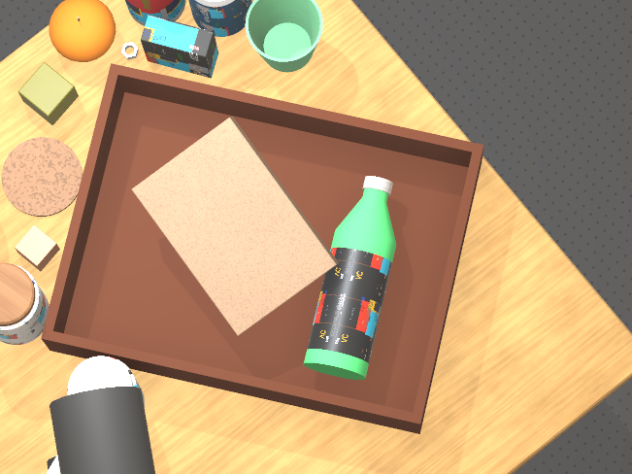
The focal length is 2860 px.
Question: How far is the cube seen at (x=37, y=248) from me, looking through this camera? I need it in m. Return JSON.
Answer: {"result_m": 3}

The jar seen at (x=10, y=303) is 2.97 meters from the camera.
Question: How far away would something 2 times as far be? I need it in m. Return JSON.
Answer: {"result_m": 5.94}

